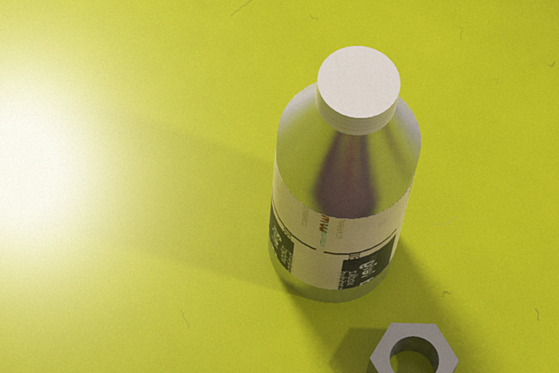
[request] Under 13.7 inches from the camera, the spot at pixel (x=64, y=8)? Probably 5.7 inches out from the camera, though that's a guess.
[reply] Nope.
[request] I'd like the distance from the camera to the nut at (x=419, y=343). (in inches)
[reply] 26.9 inches.
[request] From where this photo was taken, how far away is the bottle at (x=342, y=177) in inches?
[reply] 23.9 inches.
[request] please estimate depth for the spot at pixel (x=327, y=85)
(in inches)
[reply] 23.1 inches.
